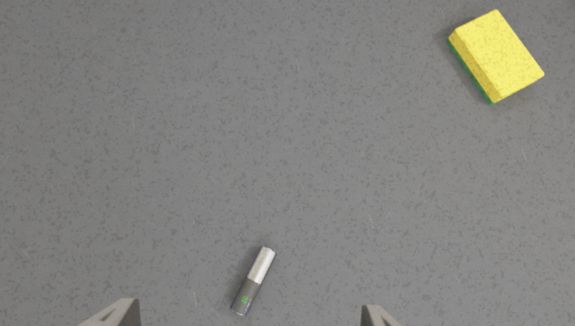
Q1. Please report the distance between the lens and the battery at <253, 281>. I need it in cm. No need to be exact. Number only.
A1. 37

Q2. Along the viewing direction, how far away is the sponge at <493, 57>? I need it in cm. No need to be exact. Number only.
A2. 44

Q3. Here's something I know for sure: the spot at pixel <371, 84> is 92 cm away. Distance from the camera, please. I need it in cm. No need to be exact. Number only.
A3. 92

